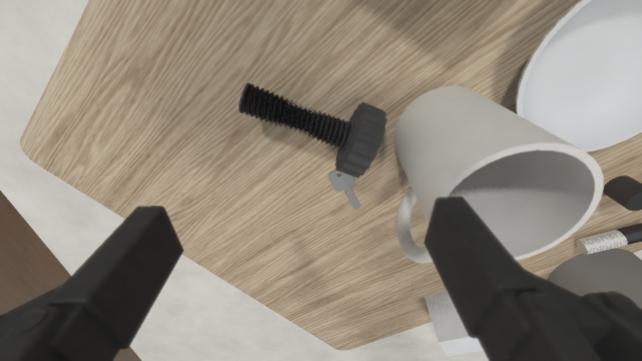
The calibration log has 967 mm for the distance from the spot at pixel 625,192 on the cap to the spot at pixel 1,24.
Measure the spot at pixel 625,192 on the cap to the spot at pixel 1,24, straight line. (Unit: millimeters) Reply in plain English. The straight-line distance between the spot at pixel 625,192 on the cap and the spot at pixel 1,24 is 967 mm.
